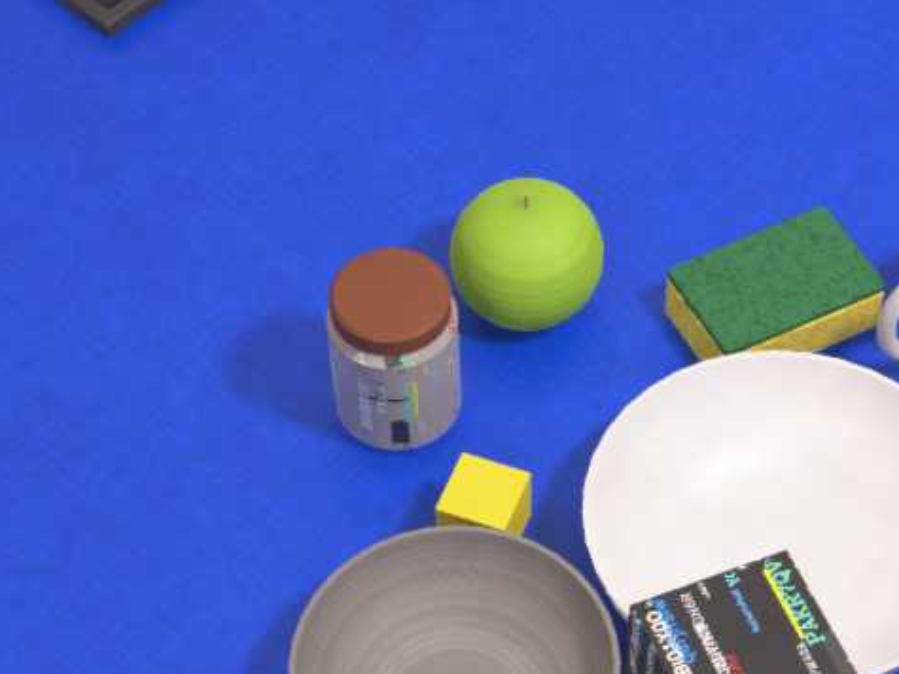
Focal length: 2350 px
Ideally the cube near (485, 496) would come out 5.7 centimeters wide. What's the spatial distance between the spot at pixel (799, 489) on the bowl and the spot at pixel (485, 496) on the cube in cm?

~16.7 centimeters.

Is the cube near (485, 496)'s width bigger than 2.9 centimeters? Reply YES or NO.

YES.

